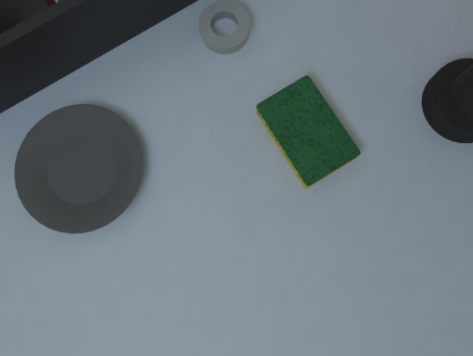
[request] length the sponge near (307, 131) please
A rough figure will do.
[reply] 0.11 metres
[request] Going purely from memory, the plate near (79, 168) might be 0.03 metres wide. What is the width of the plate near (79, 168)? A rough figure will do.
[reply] 0.14 metres
